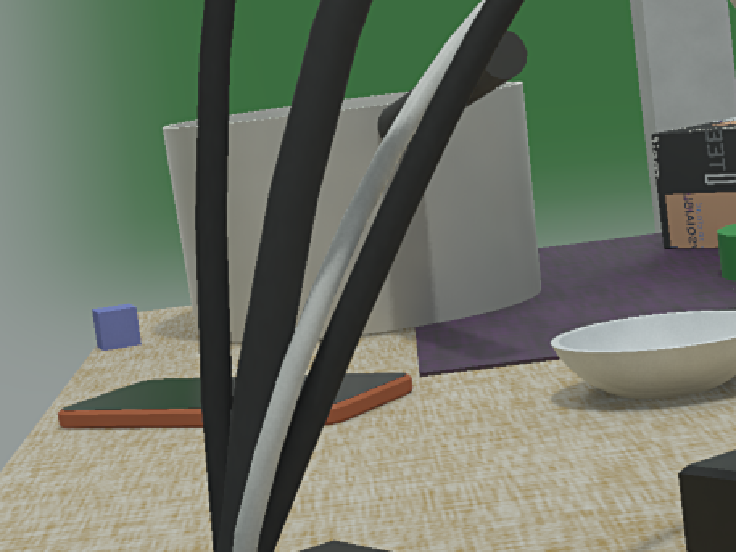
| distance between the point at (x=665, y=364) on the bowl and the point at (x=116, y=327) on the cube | 0.437m |
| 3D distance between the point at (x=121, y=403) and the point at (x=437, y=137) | 0.477m |
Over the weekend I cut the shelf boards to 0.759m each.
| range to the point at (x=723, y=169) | 1.193m |
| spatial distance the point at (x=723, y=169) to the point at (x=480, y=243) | 0.209m |
